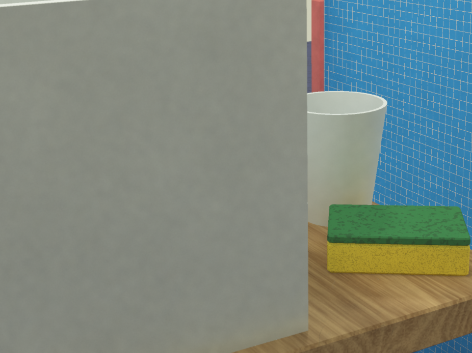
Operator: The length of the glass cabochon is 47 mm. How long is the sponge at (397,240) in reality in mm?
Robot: 101 mm.
